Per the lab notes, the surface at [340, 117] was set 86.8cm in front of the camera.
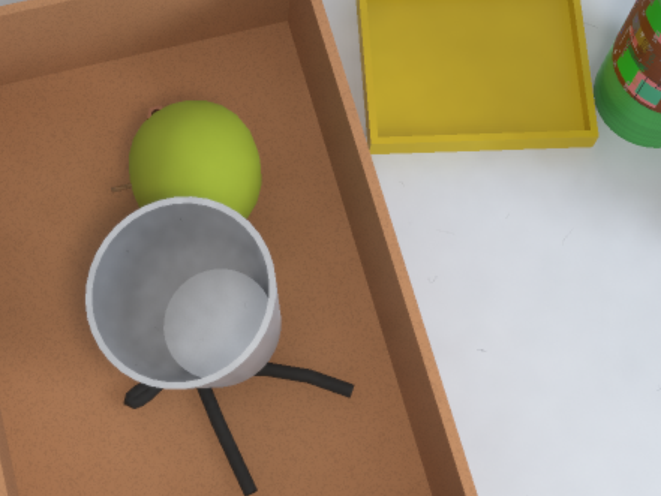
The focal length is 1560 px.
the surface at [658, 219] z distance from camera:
93.9cm.
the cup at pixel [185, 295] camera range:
87.7cm.
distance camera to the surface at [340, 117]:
86.8cm.
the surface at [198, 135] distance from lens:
84.4cm.
